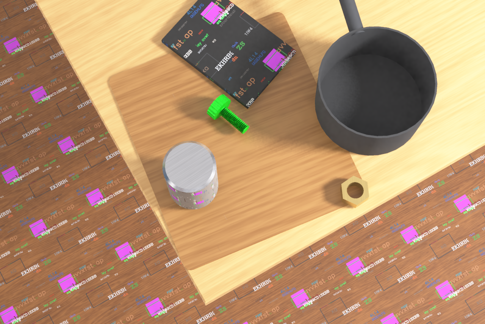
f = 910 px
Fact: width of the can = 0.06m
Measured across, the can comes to 0.06m.
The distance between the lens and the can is 1.05m.
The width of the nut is 0.04m.
